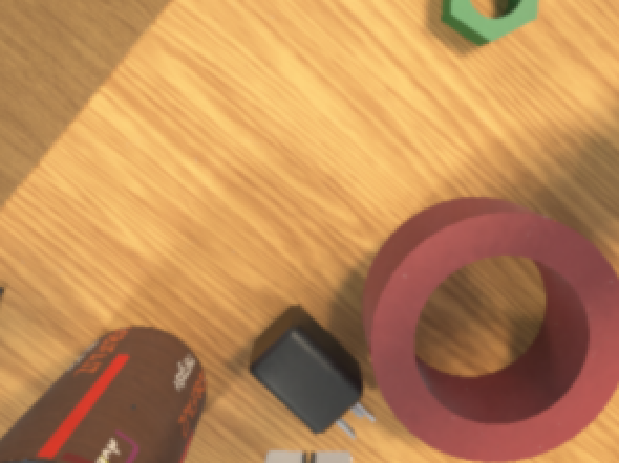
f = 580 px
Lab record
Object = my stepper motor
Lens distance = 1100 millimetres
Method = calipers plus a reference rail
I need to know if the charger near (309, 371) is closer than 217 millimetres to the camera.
No
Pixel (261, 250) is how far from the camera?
The distance from the camera to pixel (261, 250) is 291 millimetres.
